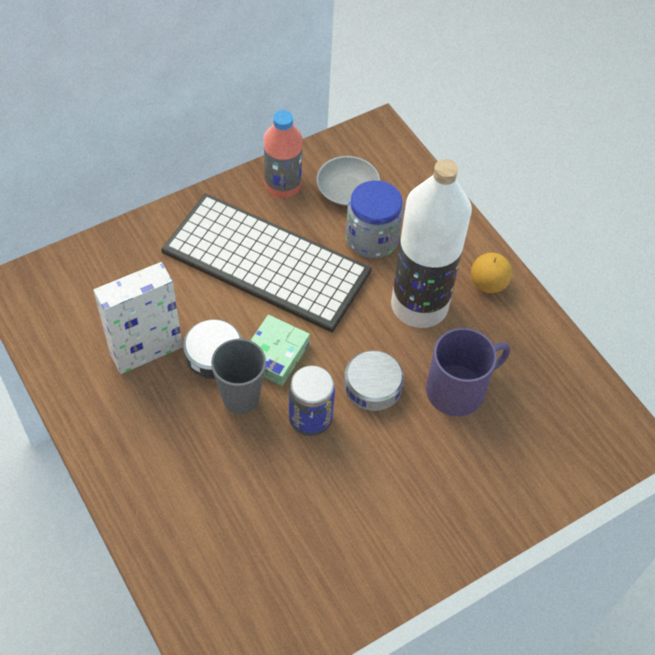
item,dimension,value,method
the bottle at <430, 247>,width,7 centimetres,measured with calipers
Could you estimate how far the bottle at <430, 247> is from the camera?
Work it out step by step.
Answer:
True span ≈ 7.0 cm (your figure)
Opposite edges: (401, 236), (461, 250)
Span in pixels = √((461 − 401)² + (250 − 236)²) = 62 px
Focal length ≈ 1060 px
Depth = focal length × true span ÷ span in pixels = 1060 × 7.0 ÷ 62 = 119.7 cm
